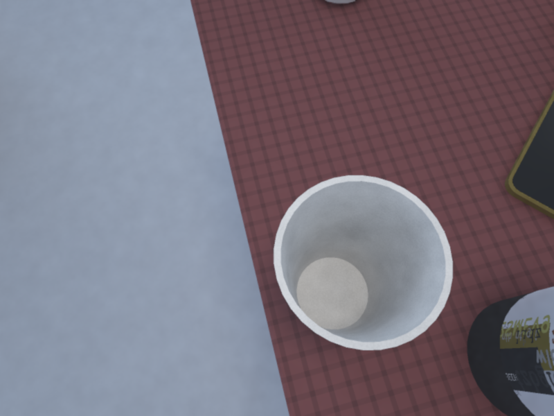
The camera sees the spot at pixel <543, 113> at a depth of 31 cm.
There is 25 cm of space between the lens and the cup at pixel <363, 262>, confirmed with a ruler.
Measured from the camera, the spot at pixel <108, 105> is 127 cm away.
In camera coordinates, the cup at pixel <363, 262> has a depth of 25 cm.
